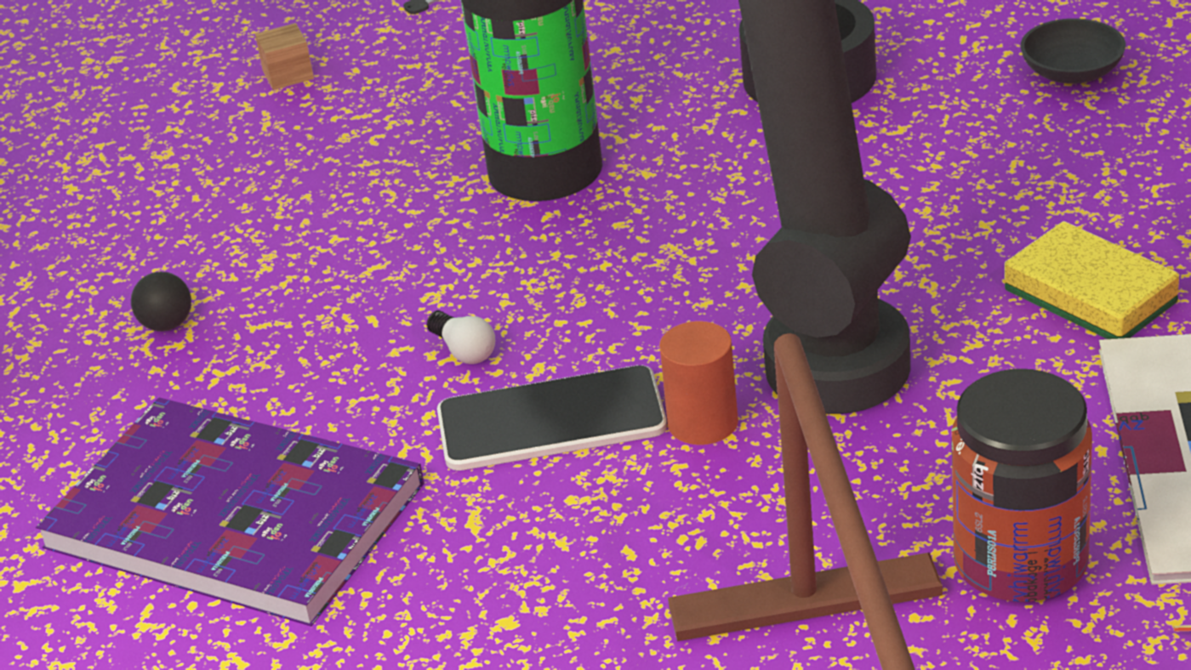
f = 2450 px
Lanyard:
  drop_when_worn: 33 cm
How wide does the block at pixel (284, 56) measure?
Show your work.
Distance ≈ 198.8 cm
Edge pixels: (261, 62), (307, 50)
Apparent size = √((307 − 261)² + (62 − 50)²) = 48 px
True size = distance × apparent size / focal length = 198.8 × 48 / 2450 = 3.9 cm
